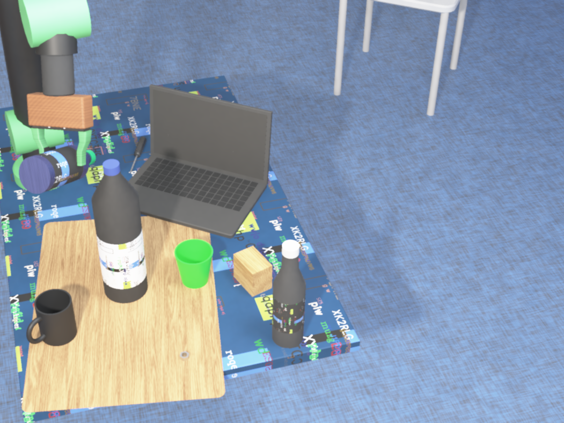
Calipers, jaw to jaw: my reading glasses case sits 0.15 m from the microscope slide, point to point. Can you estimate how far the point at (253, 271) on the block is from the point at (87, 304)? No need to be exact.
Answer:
0.3 m.
